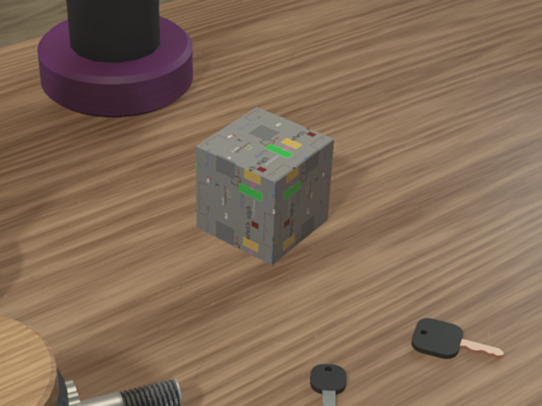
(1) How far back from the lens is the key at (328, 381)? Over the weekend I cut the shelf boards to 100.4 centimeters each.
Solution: approximately 58.3 centimeters
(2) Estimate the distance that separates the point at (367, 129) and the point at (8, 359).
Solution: approximately 41.6 centimeters
